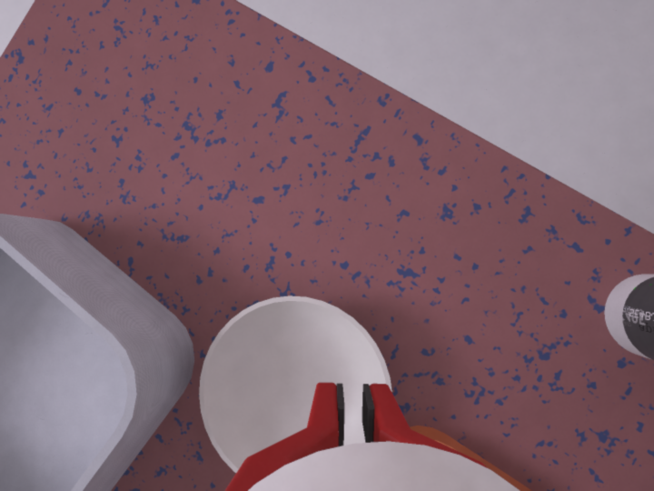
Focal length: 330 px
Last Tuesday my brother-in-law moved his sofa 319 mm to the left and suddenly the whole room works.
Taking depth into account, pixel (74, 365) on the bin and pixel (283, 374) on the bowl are 163 mm apart.
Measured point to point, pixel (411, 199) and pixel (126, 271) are 221 mm apart.
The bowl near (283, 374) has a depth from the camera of 231 mm.
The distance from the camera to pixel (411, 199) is 231 mm.
